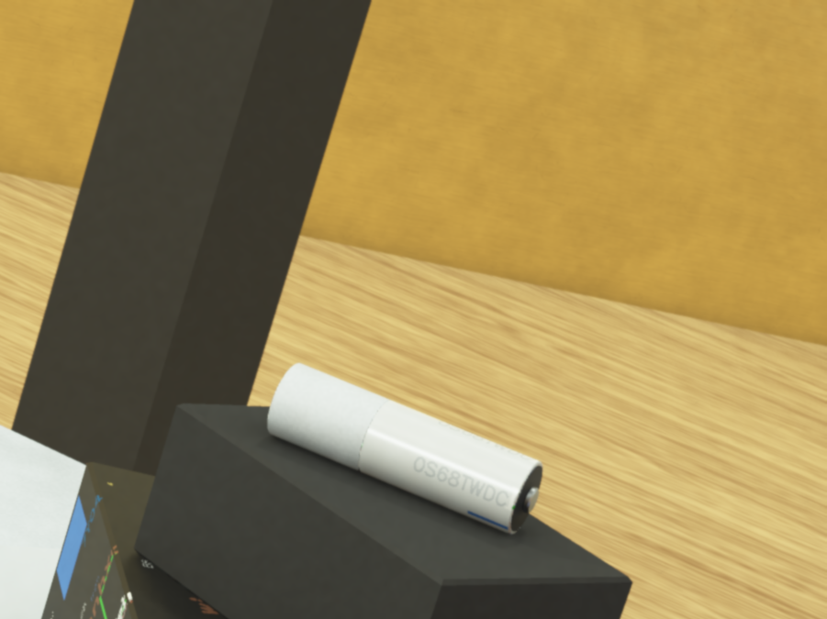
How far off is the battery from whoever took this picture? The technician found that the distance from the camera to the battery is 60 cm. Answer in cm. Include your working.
Distance from the camera = 60.0 cm (given)
So the depth is 60.0 cm.
